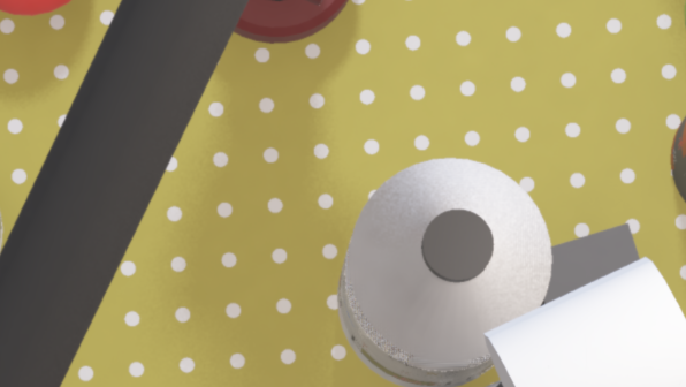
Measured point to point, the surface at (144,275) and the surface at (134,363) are 0.04m apart.
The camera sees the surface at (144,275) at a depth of 2.73m.
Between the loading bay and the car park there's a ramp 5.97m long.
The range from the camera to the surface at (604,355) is 1.89m.
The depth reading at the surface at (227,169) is 2.74m.
